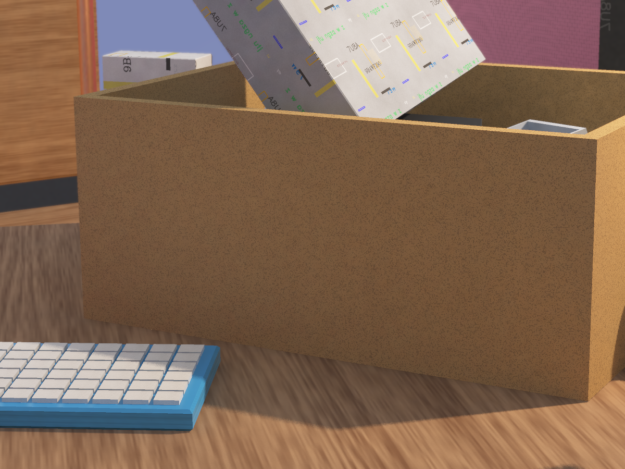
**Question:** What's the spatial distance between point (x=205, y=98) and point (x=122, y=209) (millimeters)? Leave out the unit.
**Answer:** 172

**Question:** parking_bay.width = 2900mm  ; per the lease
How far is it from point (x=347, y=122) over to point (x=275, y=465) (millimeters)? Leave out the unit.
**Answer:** 254

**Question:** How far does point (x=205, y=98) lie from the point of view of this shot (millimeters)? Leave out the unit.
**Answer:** 1271

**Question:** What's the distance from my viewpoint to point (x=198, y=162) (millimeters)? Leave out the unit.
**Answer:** 1094

